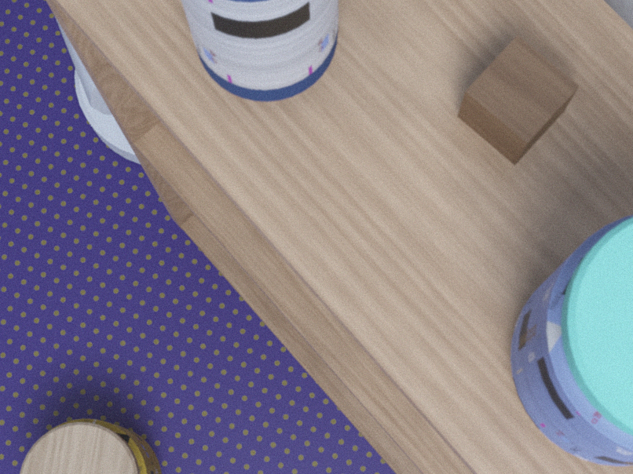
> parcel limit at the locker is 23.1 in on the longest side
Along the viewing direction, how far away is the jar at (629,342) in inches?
About 14.1 in.
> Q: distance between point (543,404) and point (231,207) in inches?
About 13 in.
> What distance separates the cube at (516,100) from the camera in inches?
About 17.9 in.
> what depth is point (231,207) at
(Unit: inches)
About 27.9 in.
